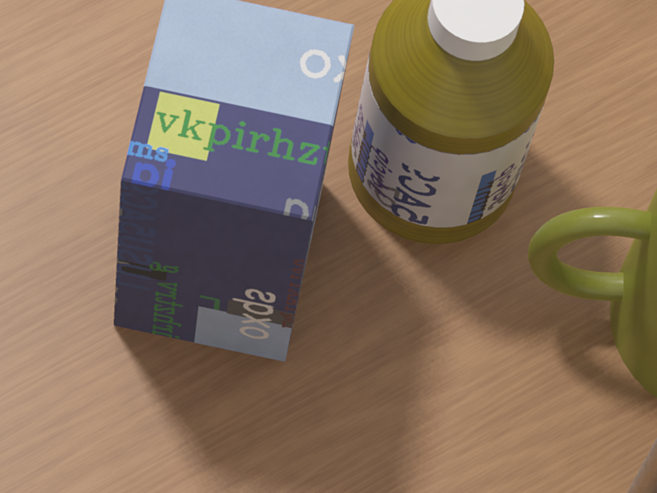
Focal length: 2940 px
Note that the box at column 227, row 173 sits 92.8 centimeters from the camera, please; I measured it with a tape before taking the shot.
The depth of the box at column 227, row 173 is 92.8 centimeters.
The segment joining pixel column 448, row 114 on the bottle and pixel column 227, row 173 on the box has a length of 8.8 centimeters.
